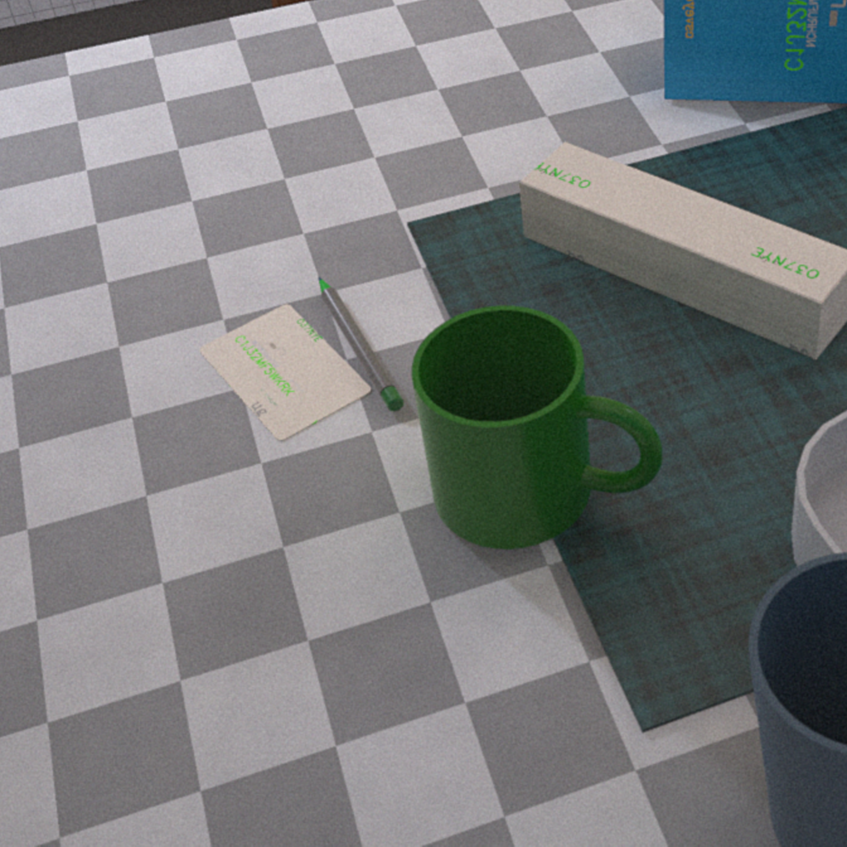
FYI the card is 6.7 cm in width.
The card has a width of 6.7 cm.
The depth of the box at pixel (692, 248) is 93.8 cm.
